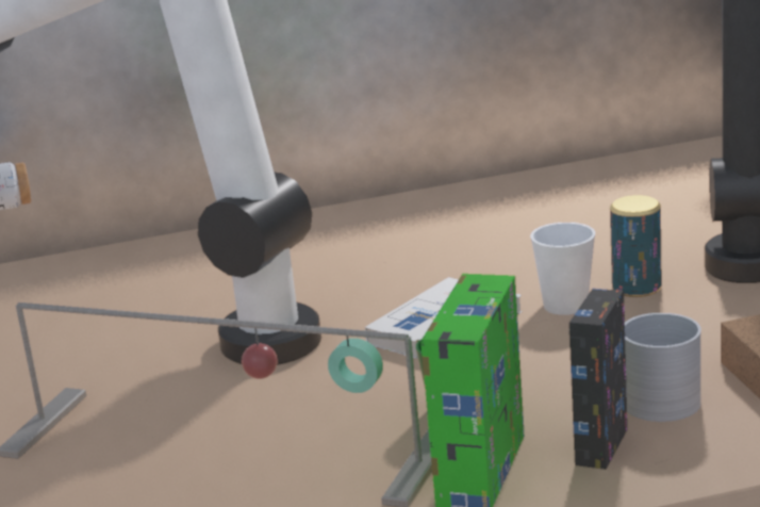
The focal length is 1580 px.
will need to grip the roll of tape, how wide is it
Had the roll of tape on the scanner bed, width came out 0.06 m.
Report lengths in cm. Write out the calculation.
Physical size ≈ 6.0 cm, as given
Answer: 6.0 cm
